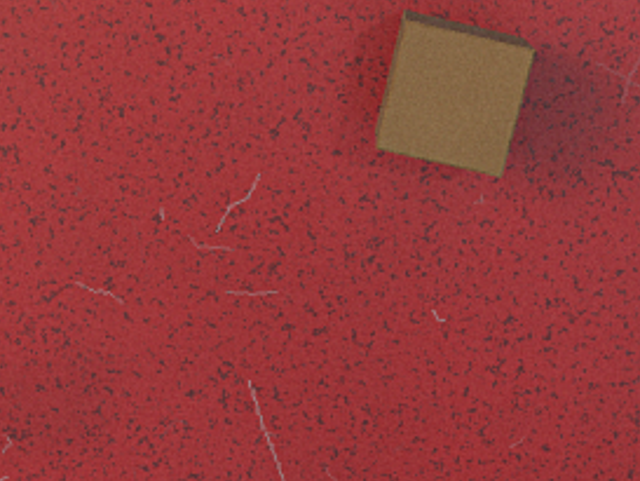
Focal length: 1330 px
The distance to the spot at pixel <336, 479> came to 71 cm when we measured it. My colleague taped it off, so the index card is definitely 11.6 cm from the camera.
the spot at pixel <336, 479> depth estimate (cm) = 71
